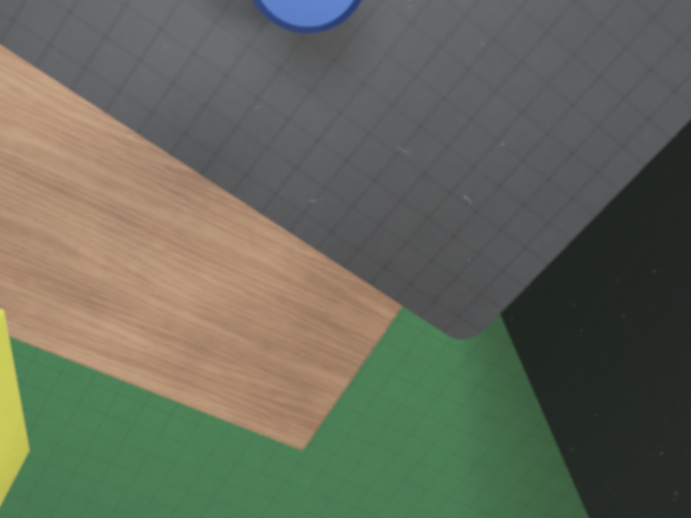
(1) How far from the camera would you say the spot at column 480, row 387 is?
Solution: 1615 mm.
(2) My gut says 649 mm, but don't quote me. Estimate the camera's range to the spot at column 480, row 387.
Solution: 1615 mm.
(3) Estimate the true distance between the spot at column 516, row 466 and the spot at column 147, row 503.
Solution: 784 mm.
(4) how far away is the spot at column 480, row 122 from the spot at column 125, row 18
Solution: 225 mm.
